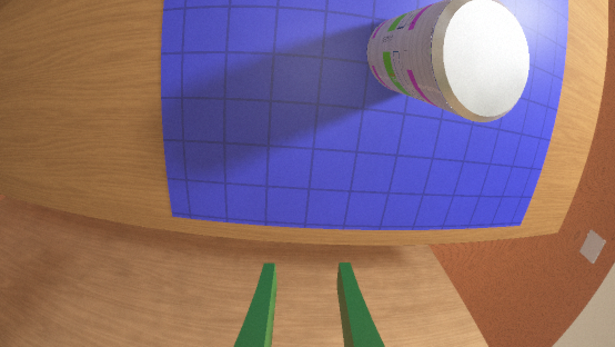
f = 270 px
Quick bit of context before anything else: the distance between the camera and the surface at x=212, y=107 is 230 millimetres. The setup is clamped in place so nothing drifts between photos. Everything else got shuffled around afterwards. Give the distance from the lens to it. 230 millimetres.
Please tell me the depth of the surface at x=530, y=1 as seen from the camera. 192 millimetres.
